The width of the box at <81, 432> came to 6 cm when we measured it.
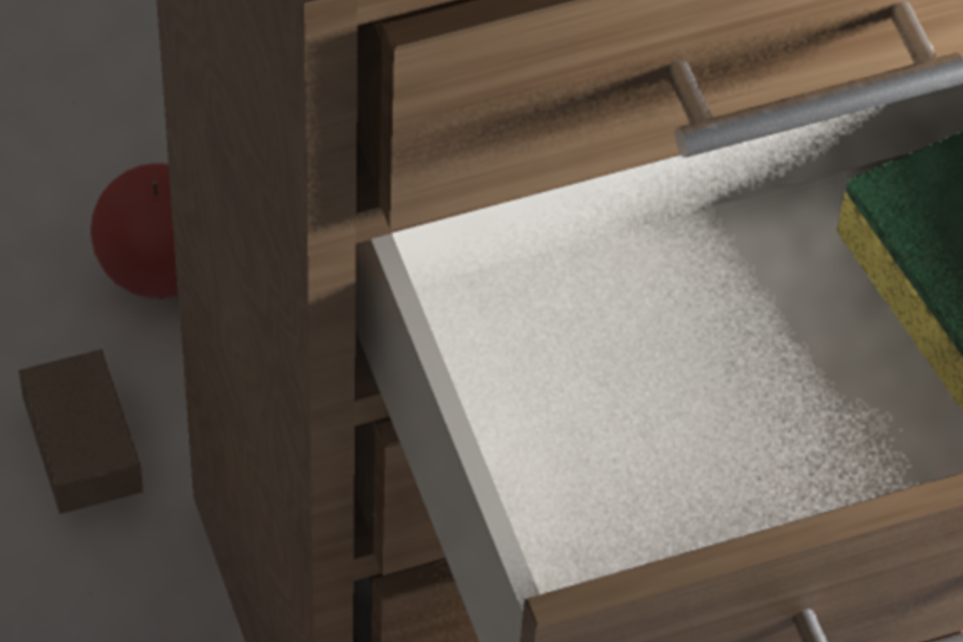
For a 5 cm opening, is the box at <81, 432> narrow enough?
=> No.
